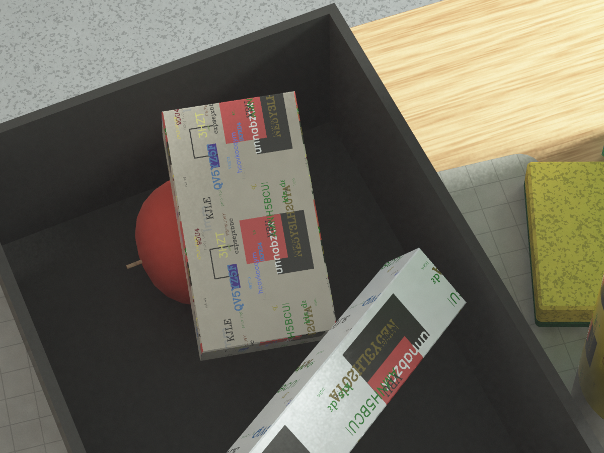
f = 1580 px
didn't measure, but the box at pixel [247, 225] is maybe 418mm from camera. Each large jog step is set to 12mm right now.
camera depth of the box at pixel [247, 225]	907mm
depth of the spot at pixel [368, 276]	1044mm
